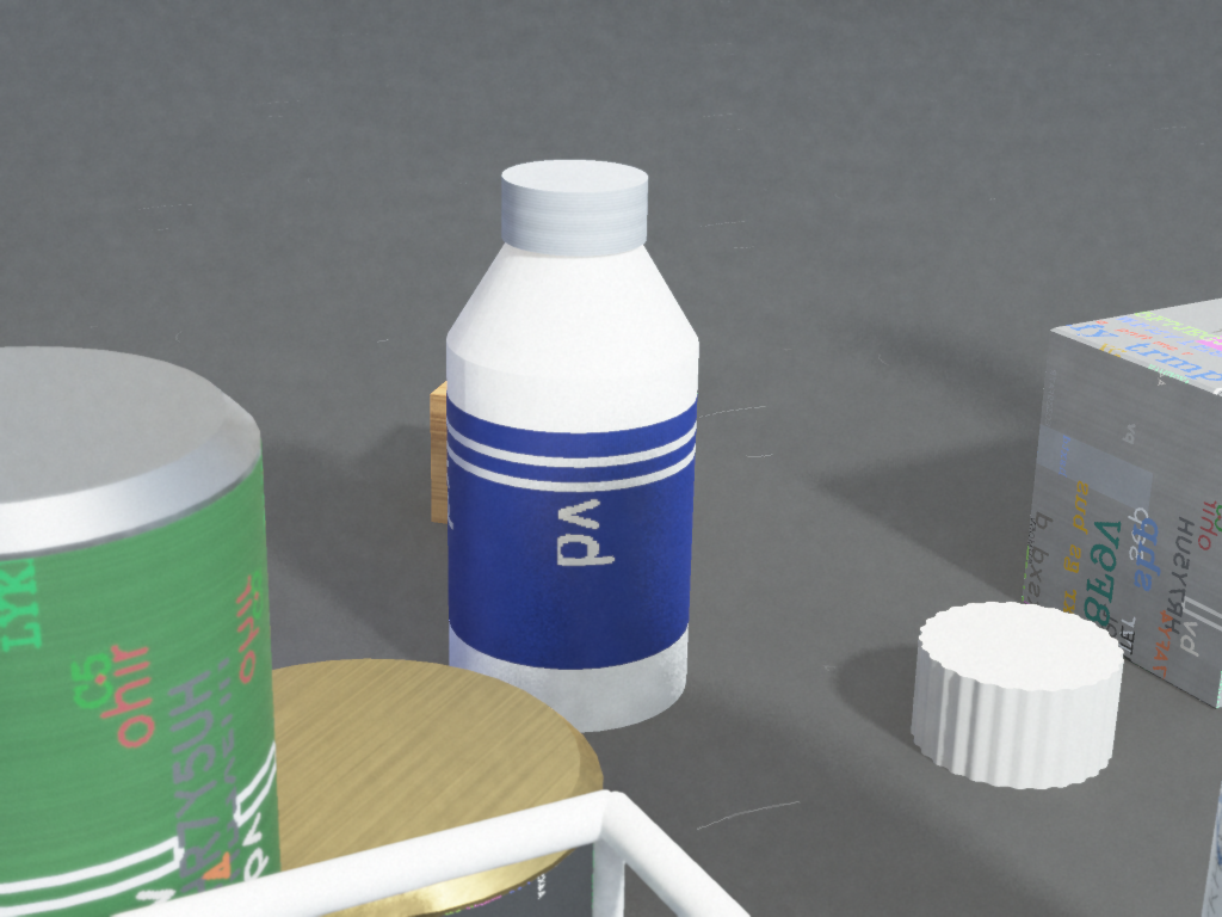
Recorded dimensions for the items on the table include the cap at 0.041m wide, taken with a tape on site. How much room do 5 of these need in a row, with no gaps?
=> 0.205m.
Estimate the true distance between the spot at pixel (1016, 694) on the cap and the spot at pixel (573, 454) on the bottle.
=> Approximately 0.101m.
